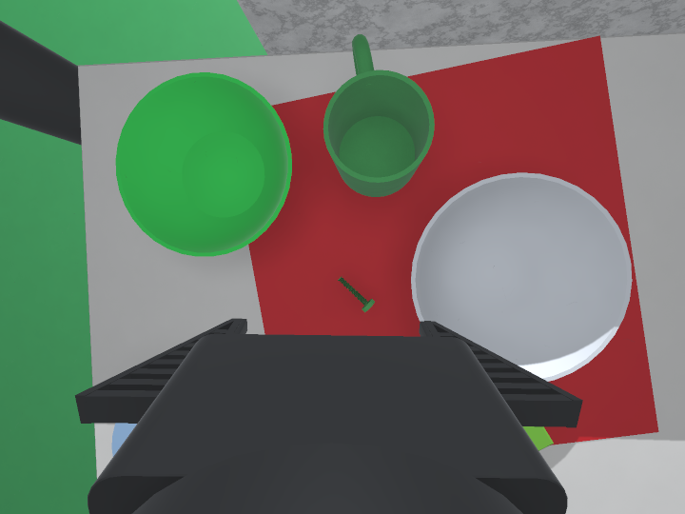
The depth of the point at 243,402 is 6.6 centimeters.
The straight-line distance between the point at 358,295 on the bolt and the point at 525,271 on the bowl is 13.1 centimeters.
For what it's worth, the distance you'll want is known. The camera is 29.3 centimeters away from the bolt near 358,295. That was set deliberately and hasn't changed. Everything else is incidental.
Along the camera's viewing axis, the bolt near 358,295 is 29.3 centimeters out.
